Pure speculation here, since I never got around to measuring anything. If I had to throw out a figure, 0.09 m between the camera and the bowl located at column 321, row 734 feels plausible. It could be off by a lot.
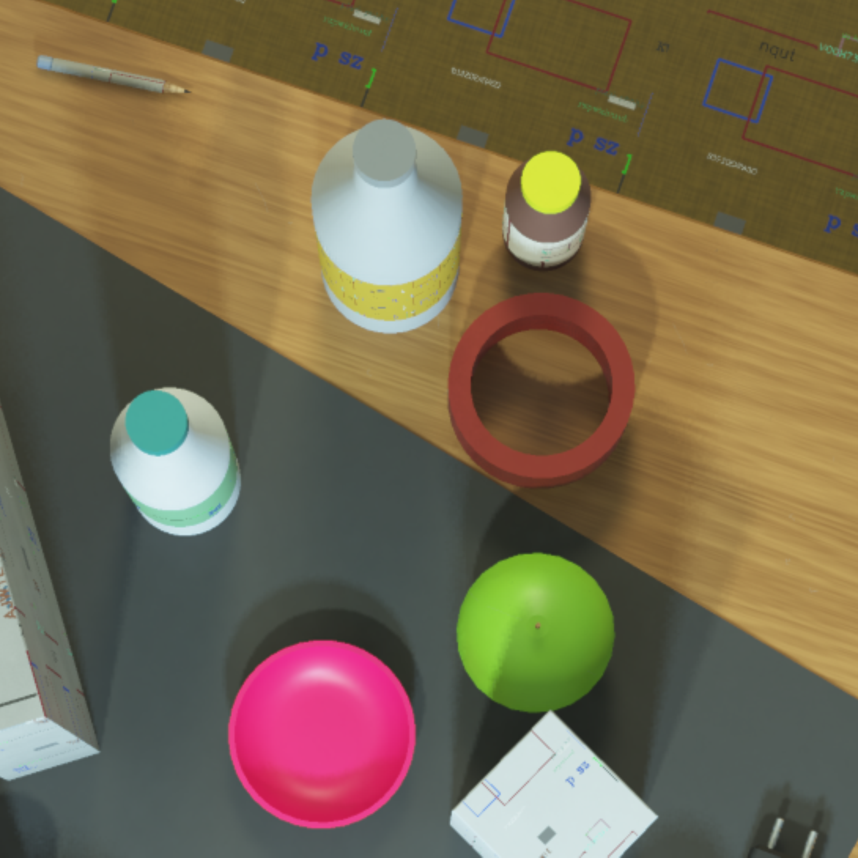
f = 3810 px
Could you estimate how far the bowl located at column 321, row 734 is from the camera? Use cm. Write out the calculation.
True size: about 9.8 cm
Opposite edges: (230, 734), (414, 734)
Size in the image = 414 - 230 = 184 px
Depth = focal length * true size / size in the image = 3810 * 9.8 / 184 = 202.9 cm
